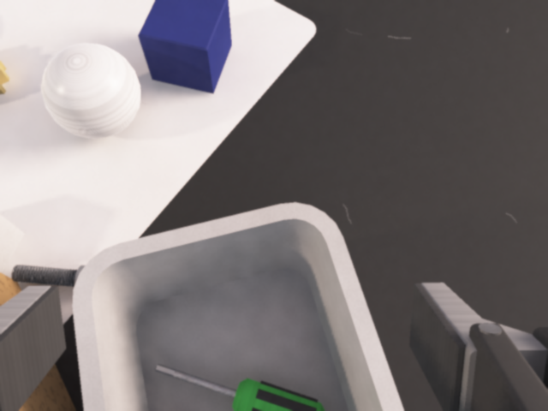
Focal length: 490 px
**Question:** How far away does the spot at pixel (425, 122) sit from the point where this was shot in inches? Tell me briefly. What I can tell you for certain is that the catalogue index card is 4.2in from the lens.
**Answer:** Somewhere near 13in.

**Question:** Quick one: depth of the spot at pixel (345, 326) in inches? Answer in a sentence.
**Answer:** I'd estimate 8.4in.

